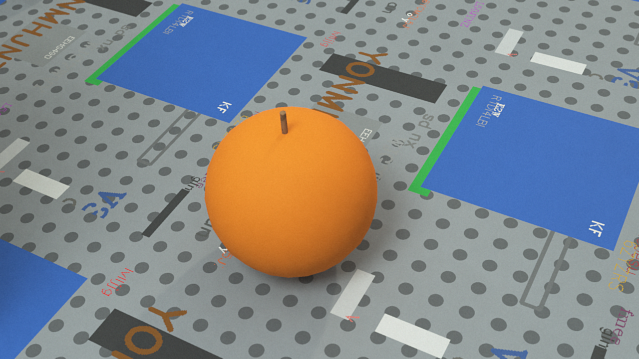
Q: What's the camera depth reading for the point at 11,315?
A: 34 centimetres
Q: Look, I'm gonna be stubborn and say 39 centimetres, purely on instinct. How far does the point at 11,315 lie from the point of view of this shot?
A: 34 centimetres
